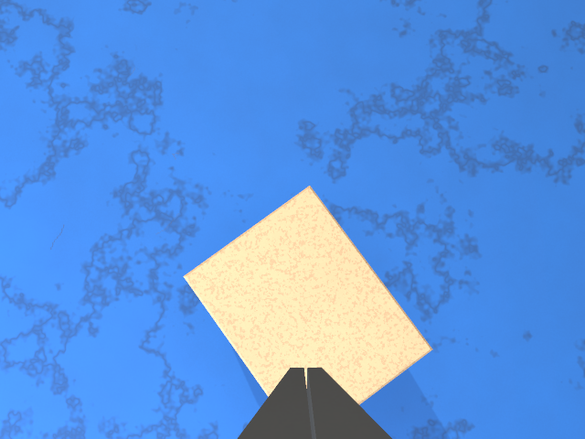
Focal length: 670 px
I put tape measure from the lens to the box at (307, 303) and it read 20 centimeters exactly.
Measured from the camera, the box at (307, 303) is 20 centimeters away.
